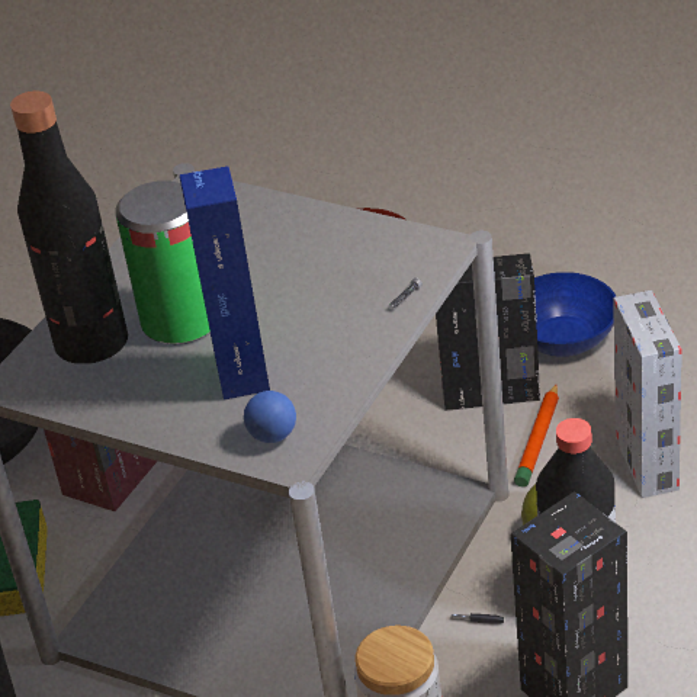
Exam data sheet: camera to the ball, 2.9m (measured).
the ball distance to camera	2.9m.
